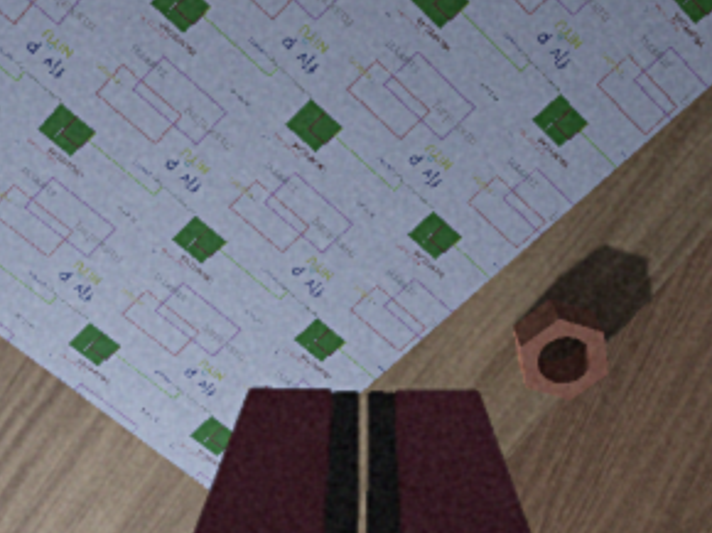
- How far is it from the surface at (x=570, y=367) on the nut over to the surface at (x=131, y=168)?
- Approx. 0.15 m.
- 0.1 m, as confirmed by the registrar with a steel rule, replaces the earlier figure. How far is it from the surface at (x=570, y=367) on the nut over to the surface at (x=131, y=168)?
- 0.1 m.
